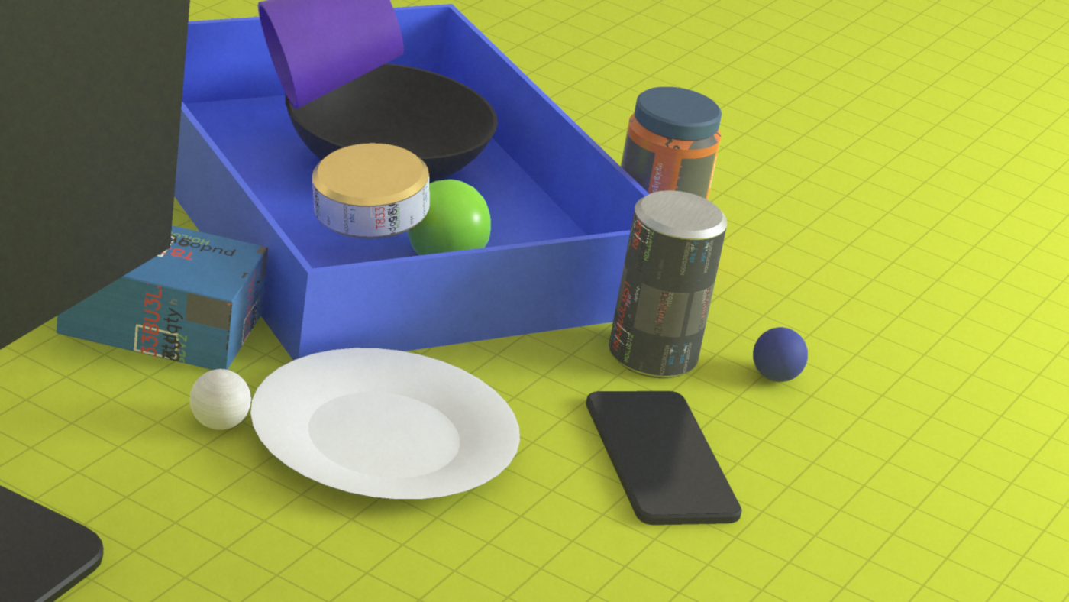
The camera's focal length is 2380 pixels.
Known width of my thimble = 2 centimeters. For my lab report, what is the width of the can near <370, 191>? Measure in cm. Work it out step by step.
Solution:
Depth ≈ 172.4 cm
Opposite edges: (313, 191), (428, 191)
Size in pixels = 428 - 313 = 115 px
Real size = depth * size in pixels / focal length = 172.4 * 115 / 2380 = 8.3 cm
